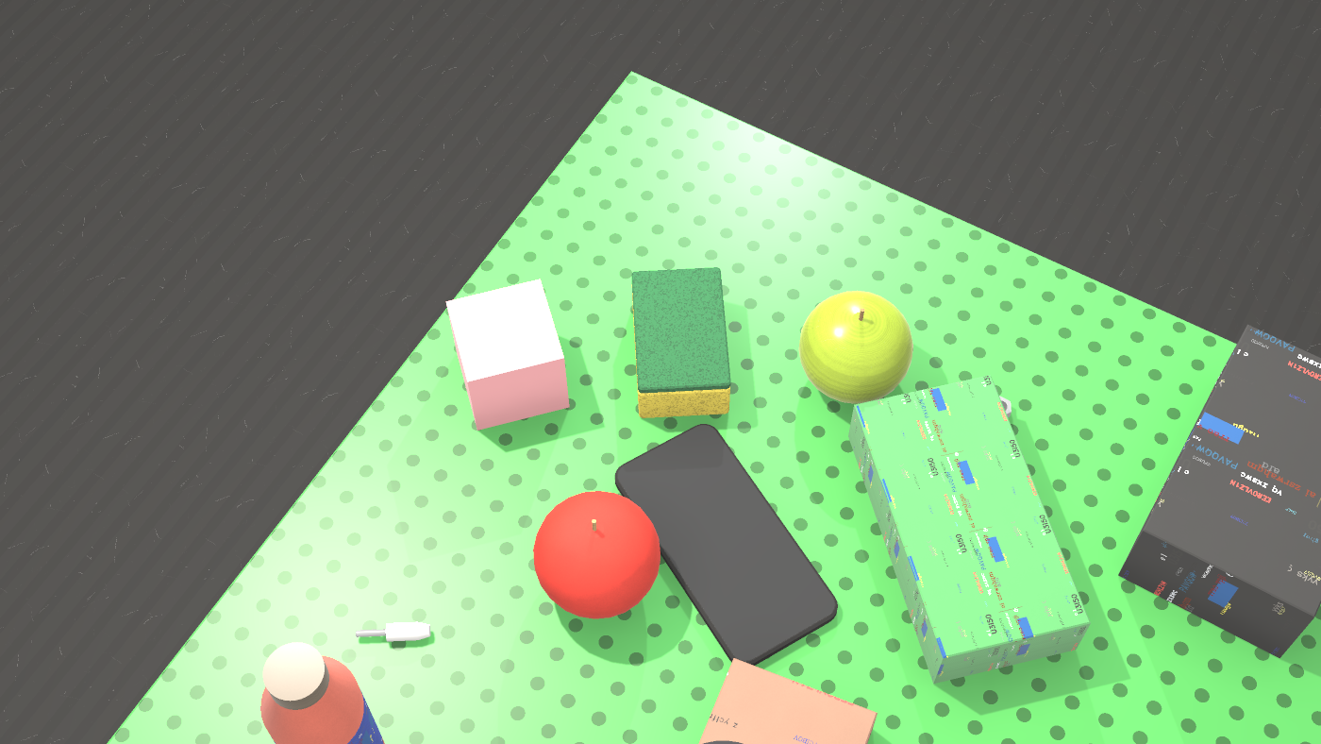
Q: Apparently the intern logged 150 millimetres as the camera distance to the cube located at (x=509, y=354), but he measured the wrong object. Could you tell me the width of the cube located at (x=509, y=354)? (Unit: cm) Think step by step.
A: Distance from the camera ≈ 100.2 cm
Opposite edges: (461, 366), (559, 341)
Span in pixels = √((559 - 461)² + (366 - 341)²) = 101 px
Focal length ≈ 1670 px
Physical span = distance from the camera · span in pixels / focal length = 100.2 · 101 / 1670 = 6.1 cm
